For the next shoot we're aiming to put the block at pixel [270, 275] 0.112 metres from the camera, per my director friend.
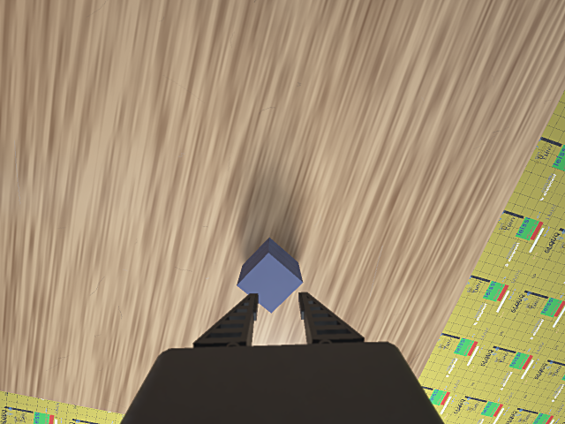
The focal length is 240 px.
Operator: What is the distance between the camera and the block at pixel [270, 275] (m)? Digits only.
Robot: 0.186
